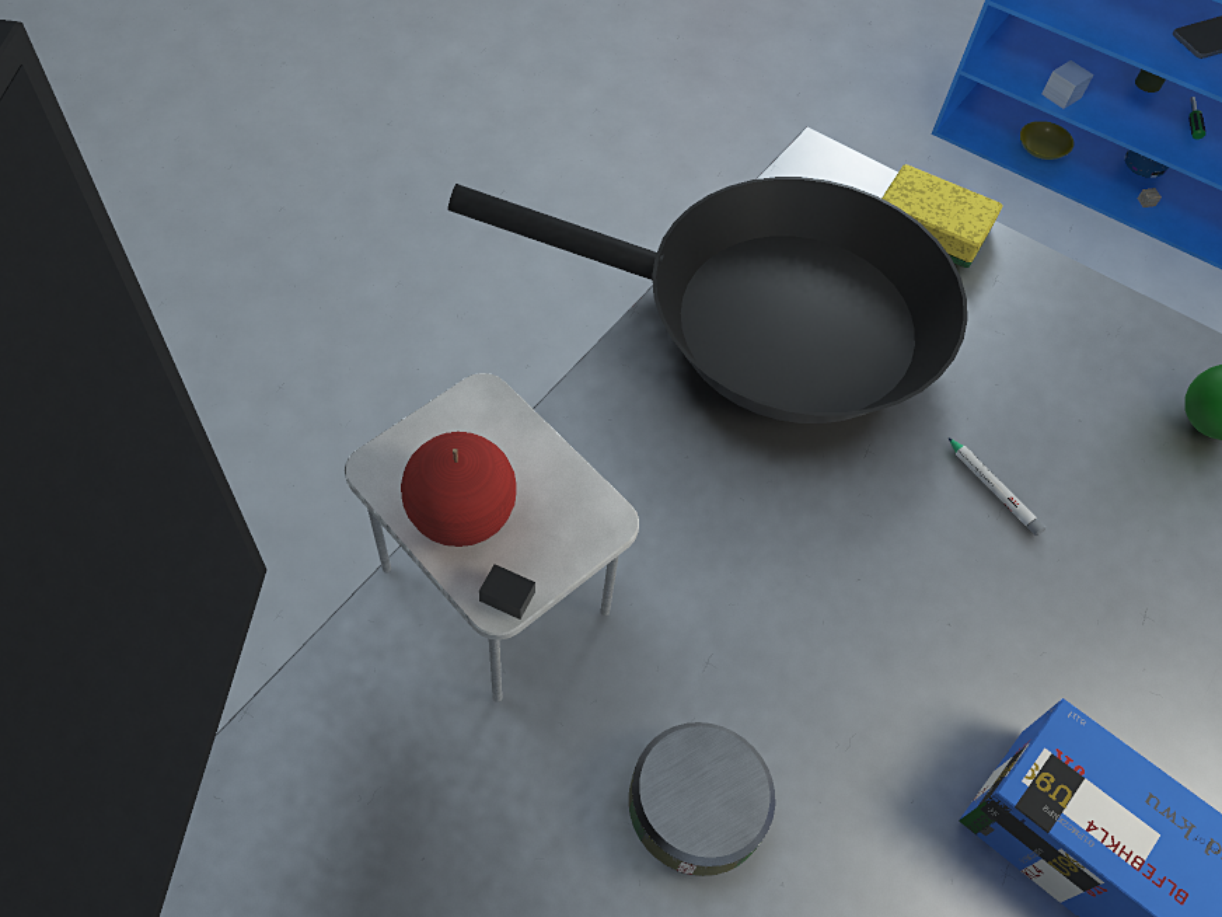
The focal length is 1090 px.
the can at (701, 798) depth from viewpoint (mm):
641
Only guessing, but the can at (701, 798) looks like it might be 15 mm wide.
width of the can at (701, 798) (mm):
84
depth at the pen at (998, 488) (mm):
785
